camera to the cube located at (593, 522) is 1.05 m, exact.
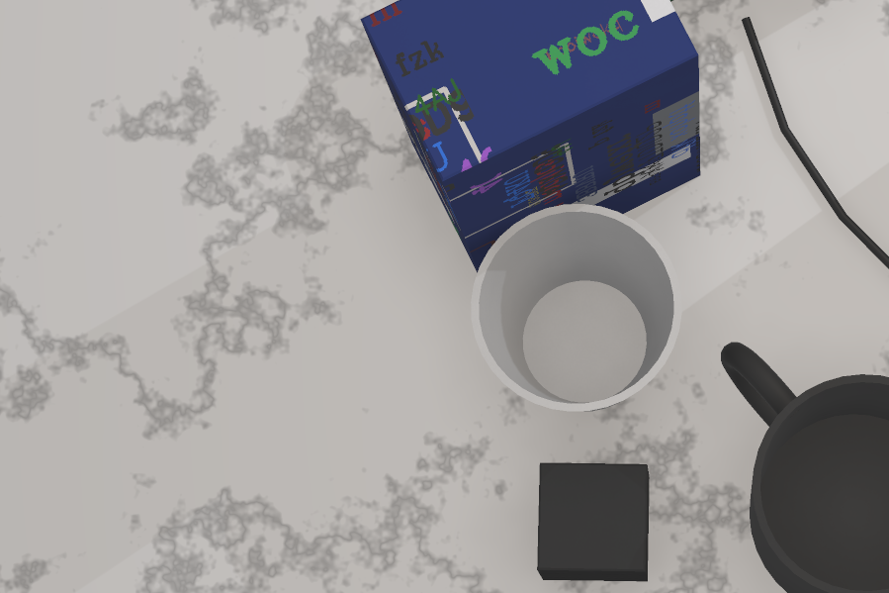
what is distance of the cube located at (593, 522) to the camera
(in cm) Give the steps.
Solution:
Depth = 105.0 cm (from the question)
So the depth is 105.0 cm.
